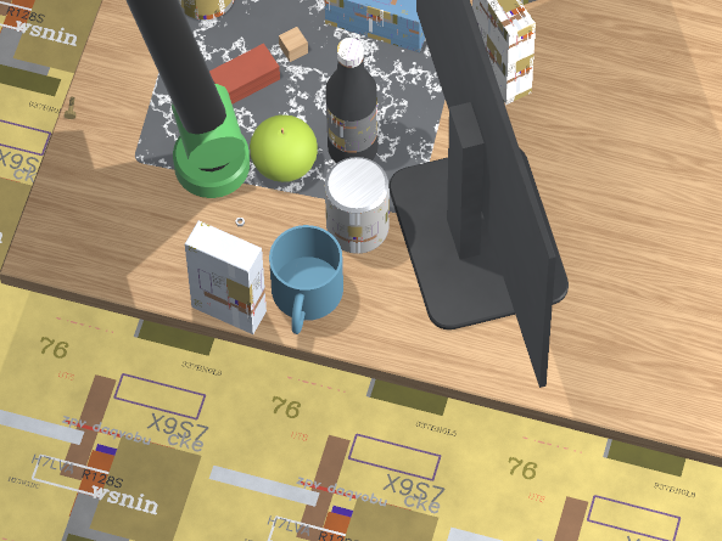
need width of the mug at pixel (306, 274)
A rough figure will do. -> Just about 8 cm.
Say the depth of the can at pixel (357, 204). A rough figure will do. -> Approximately 433 cm.
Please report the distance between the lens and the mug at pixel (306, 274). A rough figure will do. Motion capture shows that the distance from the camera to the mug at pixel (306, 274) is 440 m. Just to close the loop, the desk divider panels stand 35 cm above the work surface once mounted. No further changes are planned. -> Roughly 441 cm. The 440 m figure must have the wrong number or unit.
